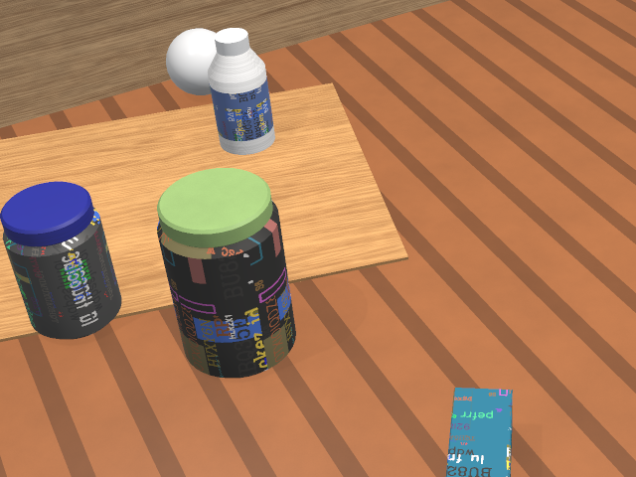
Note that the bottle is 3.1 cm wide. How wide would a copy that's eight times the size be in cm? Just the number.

24.8

